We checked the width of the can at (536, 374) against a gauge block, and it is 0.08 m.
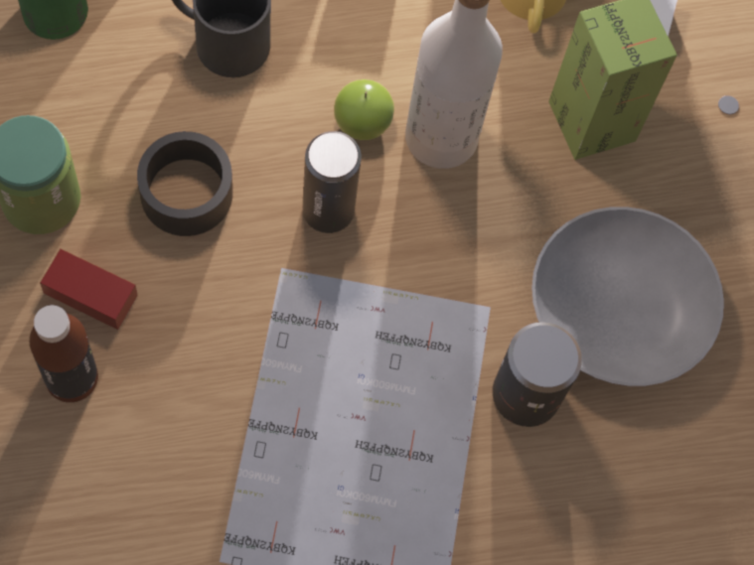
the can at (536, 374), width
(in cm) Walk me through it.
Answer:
True span = 8.0 cm (as stated)
No estimate is needed, so the answer is 8.0 cm.
